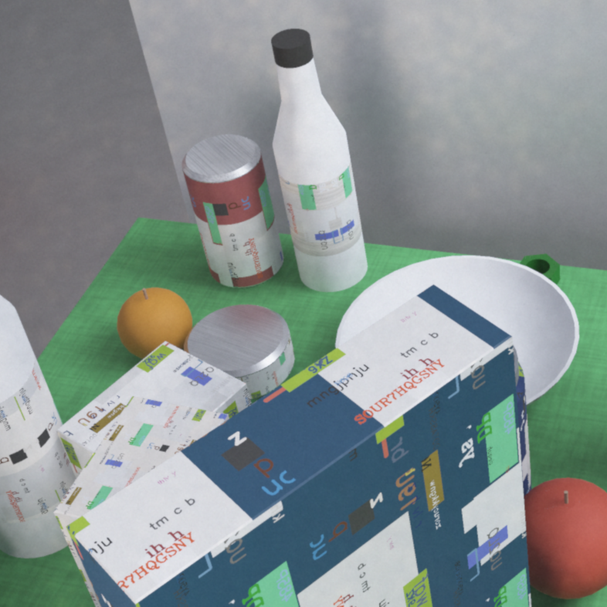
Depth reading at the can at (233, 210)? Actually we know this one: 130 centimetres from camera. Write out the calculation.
Distance = 130.0 cm, as given
No estimate is needed, so the answer is 130.0 cm.
